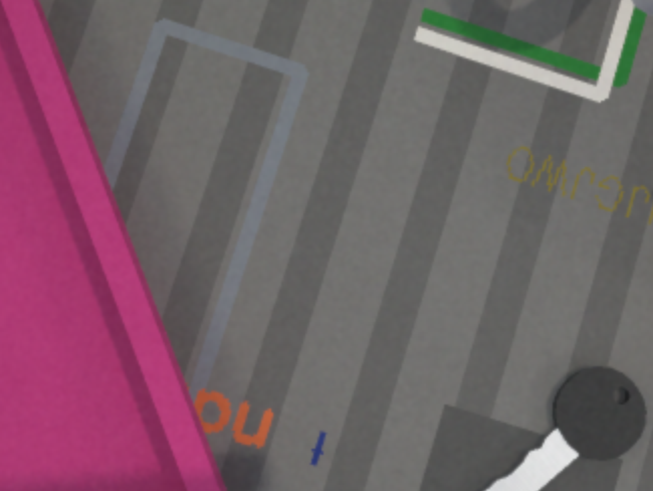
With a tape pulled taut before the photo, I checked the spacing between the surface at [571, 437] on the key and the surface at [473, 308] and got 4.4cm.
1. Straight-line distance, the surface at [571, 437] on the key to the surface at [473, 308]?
The stated value is 4.4cm.
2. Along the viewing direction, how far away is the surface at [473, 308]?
It's 25.7cm away.
